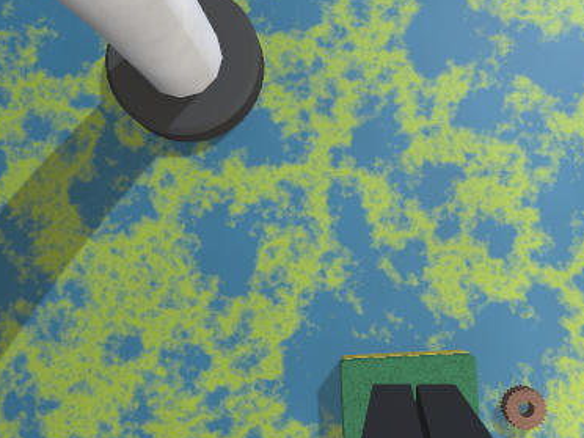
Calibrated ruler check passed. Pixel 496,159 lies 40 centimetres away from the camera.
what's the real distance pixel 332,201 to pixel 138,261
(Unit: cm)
about 13.3 centimetres
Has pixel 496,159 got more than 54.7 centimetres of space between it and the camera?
no
